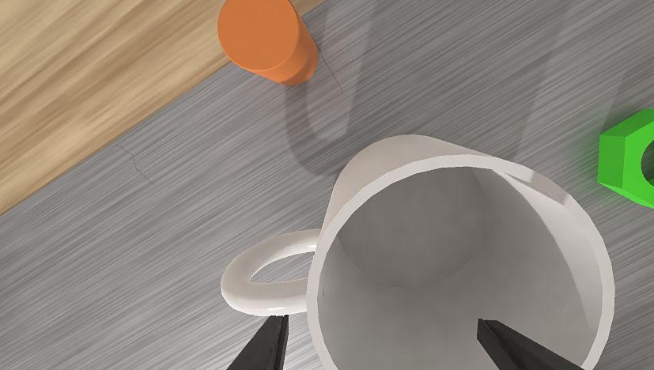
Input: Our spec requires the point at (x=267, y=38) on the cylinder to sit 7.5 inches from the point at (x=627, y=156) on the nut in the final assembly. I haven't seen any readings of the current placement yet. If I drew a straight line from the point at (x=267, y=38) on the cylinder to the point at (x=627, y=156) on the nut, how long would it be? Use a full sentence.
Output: A straight line from the point at (x=267, y=38) on the cylinder to the point at (x=627, y=156) on the nut would be 6.2 inches long.
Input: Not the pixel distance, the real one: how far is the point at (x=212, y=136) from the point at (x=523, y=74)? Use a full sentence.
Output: The straight-line distance between the point at (x=212, y=136) and the point at (x=523, y=74) is 5.9 inches.
